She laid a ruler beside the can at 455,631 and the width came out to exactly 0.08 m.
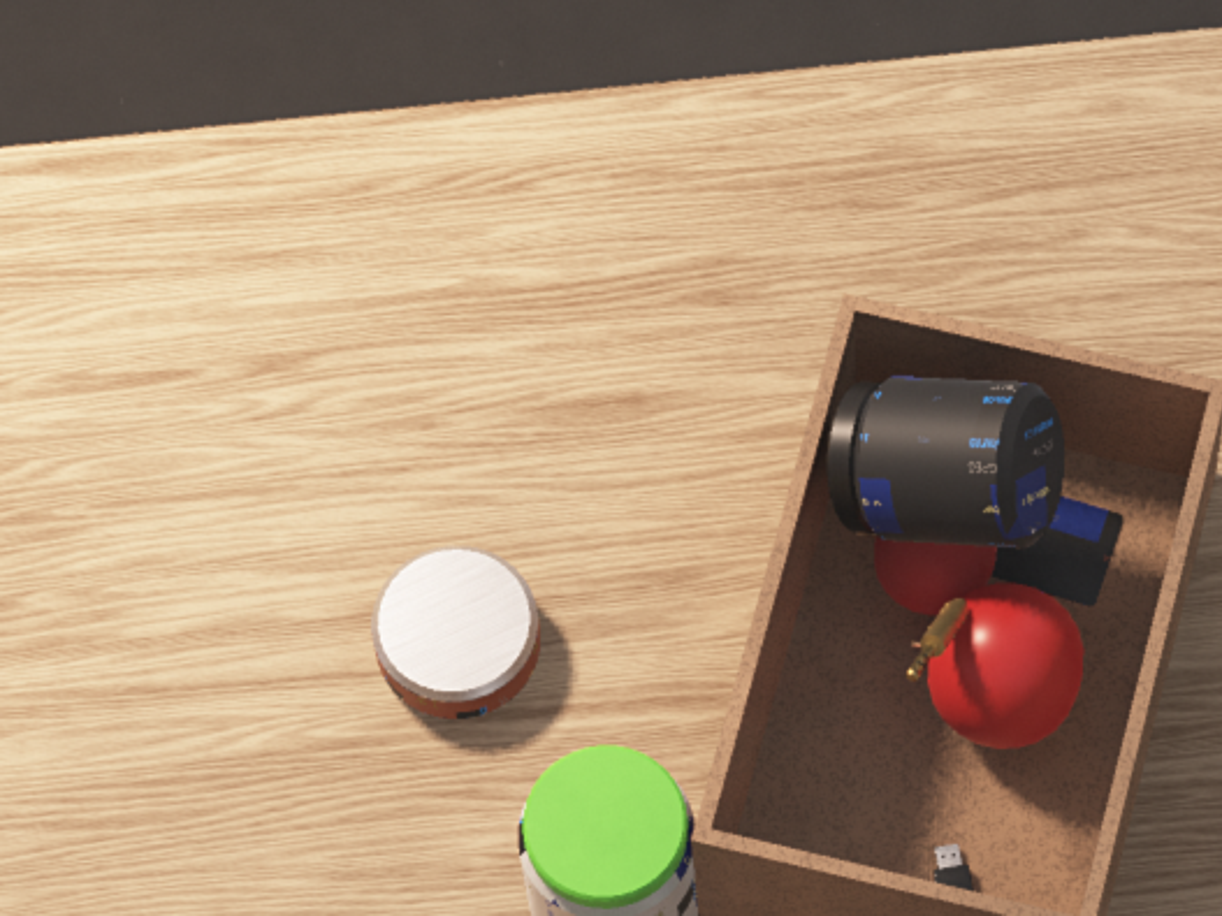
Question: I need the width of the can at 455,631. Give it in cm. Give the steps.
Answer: Physical size = 8.0 cm (given)
So the width is 8.0 cm.
